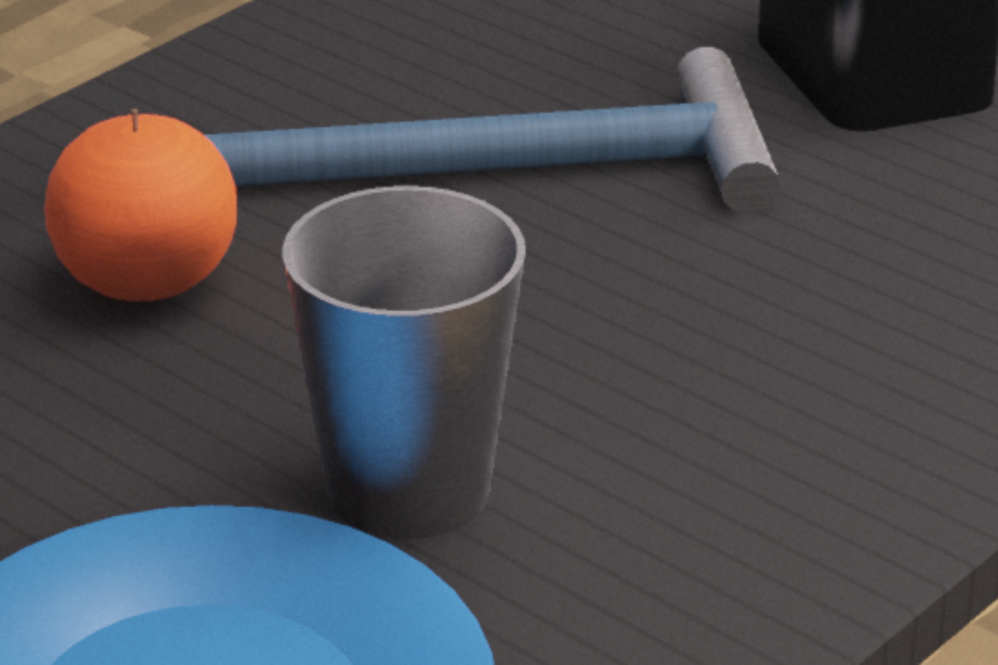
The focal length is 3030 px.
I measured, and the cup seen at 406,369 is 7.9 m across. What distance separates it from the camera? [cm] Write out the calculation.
7.9 m can't be right, so I'll go by the picture.
Physical size: about 7.9 cm
Edges: (300, 346), (506, 377)
Size in pixels = sqrt((506 - 300)^2 + (377 - 346)^2) = 208 px
Distance from the camera = focal length * physical size / size in pixels = 3030 * 7.9 / 208 = 115.1 cm
